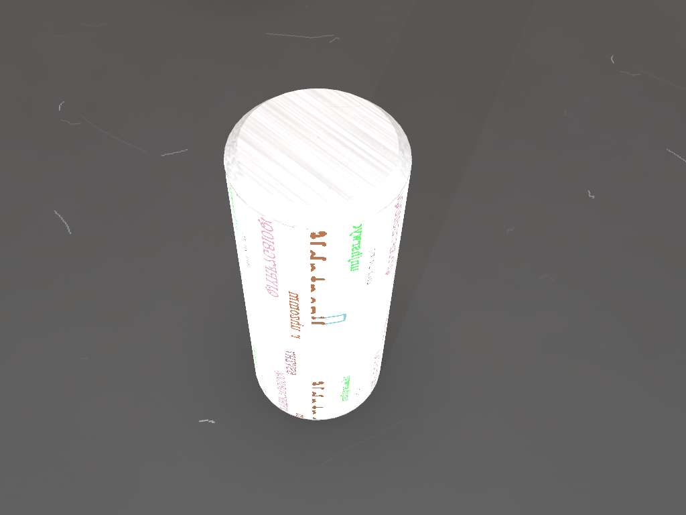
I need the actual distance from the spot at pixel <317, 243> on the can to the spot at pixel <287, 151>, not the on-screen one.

Estimated: 2.7 cm.

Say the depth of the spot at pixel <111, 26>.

Roughly 43.9 cm from the viewpoint.

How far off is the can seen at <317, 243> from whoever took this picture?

The camera is 19.5 cm from the can seen at <317, 243>.

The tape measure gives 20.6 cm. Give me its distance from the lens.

From what you told me, 20.6 cm.

